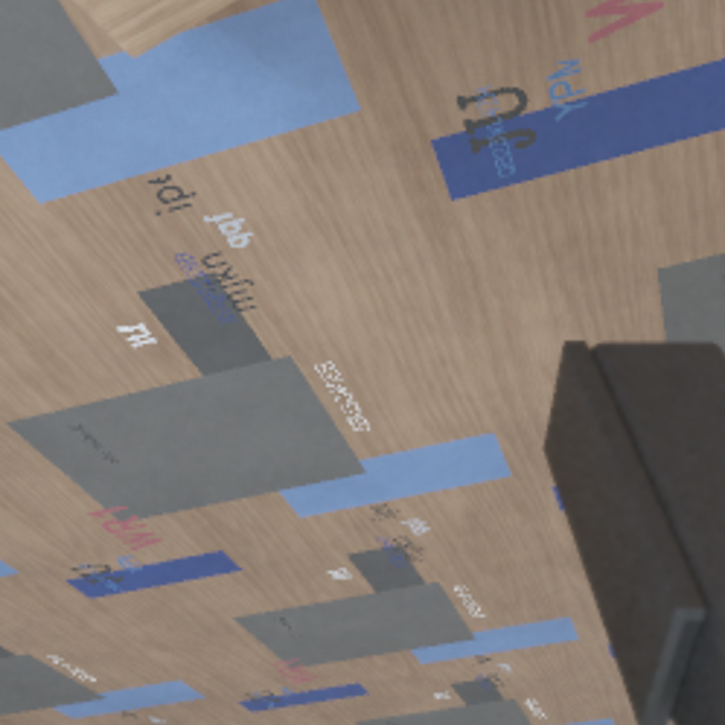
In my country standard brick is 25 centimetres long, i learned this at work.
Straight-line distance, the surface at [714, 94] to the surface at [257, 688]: 54.3 centimetres.
